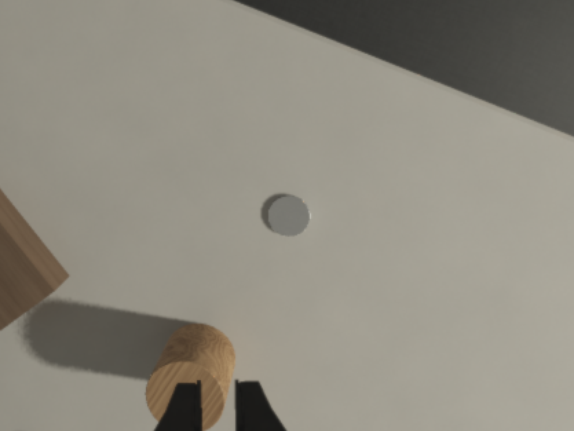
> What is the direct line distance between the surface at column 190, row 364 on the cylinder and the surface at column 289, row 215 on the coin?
Roughly 7.9 centimeters.
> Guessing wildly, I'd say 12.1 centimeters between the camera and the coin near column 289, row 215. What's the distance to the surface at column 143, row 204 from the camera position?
Roughly 30.3 centimeters.
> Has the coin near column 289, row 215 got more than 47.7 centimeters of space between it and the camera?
No.
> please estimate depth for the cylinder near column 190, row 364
Roughly 28.2 centimeters.
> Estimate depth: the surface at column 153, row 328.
Roughly 32.1 centimeters.
